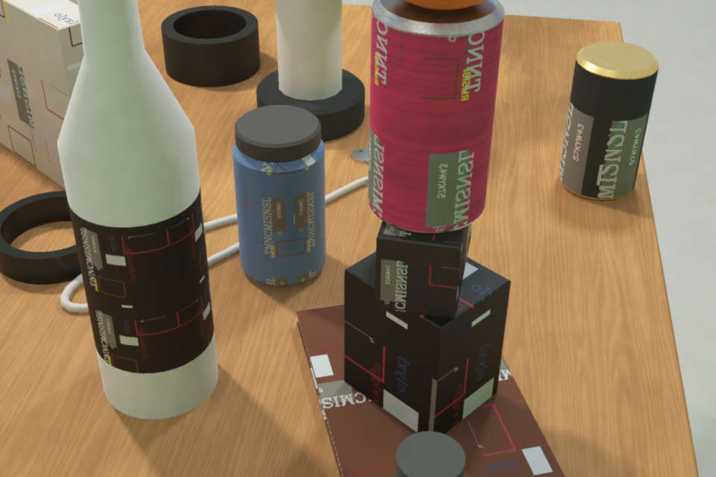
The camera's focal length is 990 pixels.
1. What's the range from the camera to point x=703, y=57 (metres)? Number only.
2.797
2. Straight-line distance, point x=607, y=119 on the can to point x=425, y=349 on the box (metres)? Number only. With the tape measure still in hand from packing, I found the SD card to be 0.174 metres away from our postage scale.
0.326
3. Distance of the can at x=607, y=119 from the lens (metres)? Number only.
0.8
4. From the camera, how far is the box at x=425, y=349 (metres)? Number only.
0.568
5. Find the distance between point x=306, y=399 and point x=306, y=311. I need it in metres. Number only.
0.077
